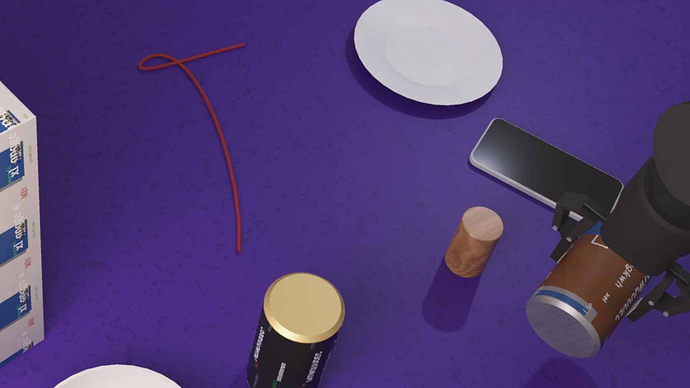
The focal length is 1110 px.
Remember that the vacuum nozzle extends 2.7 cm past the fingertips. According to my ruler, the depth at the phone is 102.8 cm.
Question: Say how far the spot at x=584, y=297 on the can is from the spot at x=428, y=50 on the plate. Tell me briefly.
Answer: 37.1 cm

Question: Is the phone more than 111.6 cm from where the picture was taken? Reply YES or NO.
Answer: NO.

